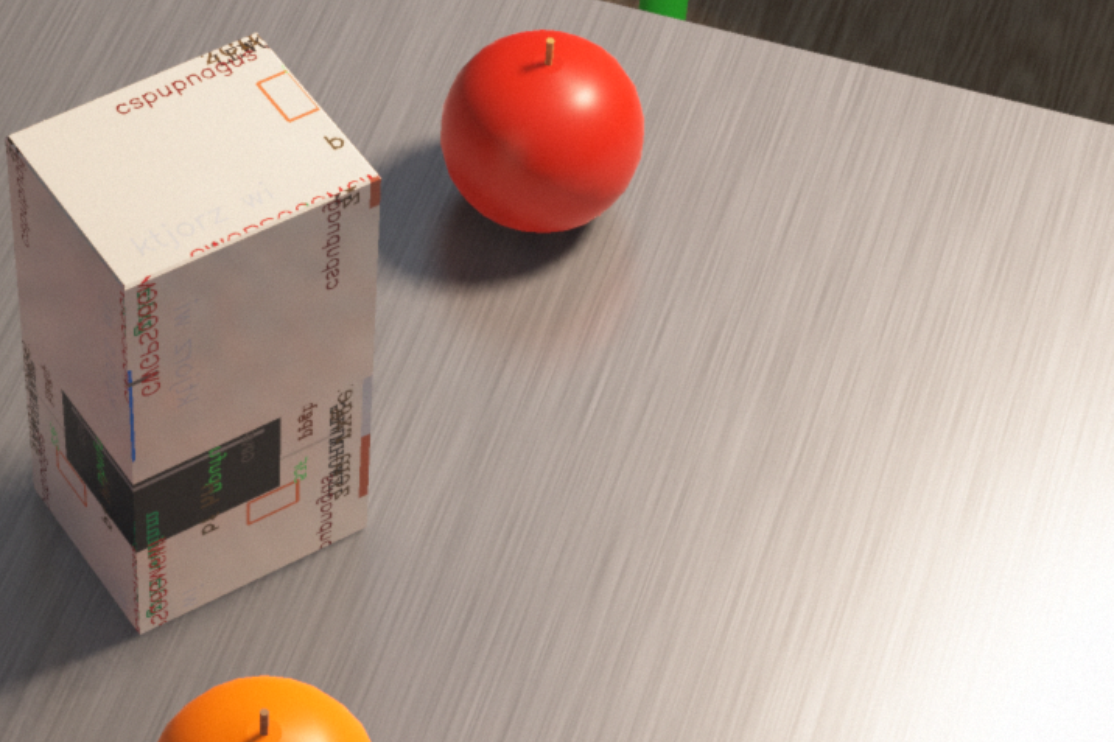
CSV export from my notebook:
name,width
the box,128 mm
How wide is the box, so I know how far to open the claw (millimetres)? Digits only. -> 128
